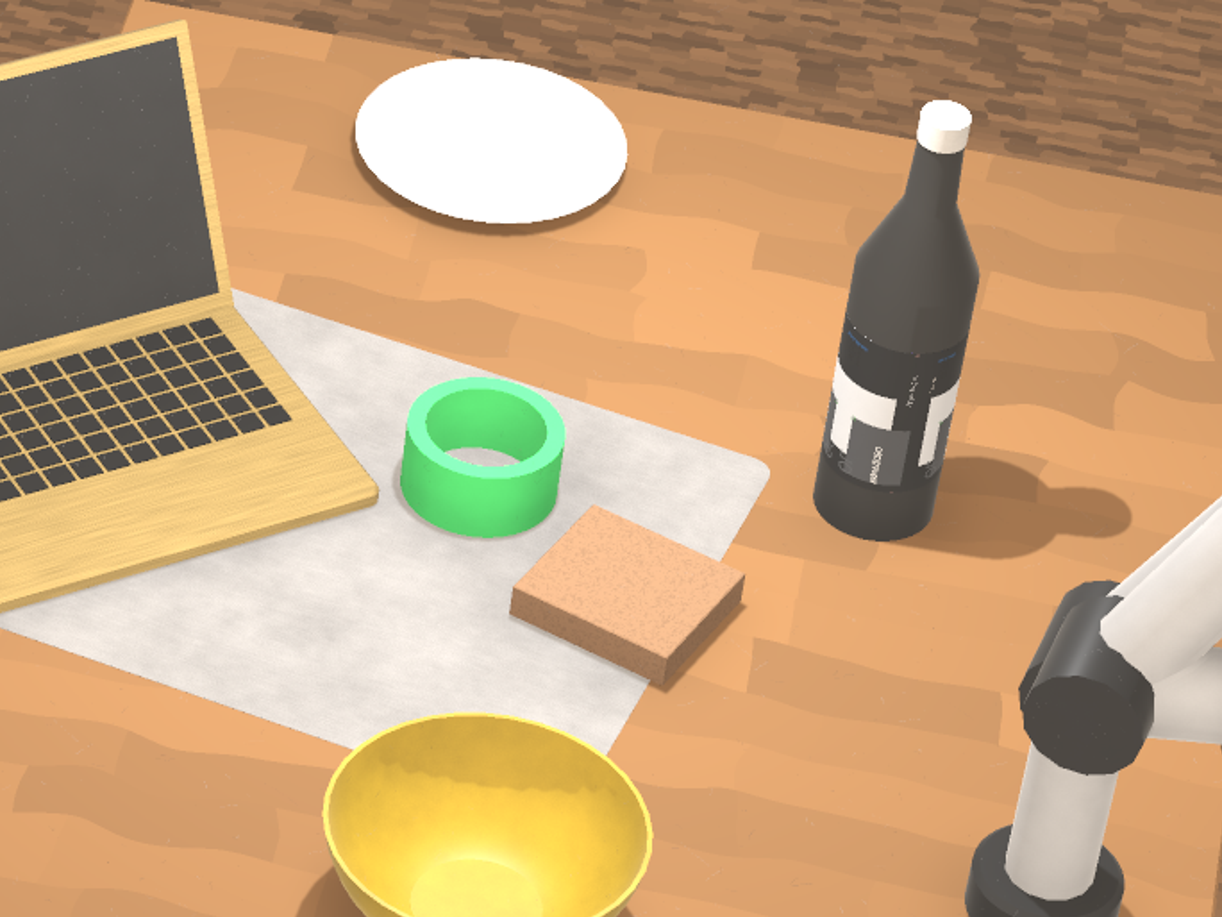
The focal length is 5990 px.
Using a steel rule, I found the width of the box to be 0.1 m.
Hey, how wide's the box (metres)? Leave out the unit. 0.1
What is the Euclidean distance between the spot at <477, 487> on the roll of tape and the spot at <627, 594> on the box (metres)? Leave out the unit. 0.1
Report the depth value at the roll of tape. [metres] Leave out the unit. 3.2
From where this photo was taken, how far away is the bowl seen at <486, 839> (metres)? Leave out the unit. 3.1
